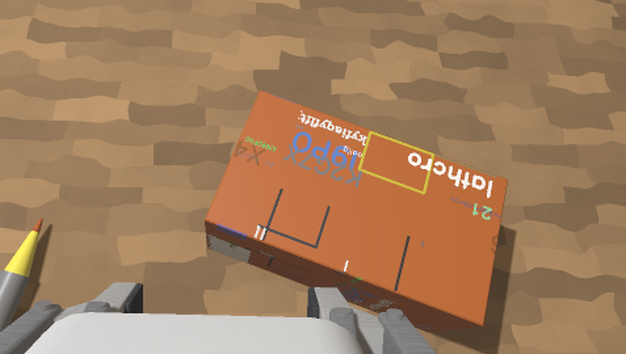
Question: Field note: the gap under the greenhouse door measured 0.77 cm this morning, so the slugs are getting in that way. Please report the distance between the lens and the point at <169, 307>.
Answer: Around 30 cm.

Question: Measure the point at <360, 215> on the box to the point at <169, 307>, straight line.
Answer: Around 14 cm, point to point.

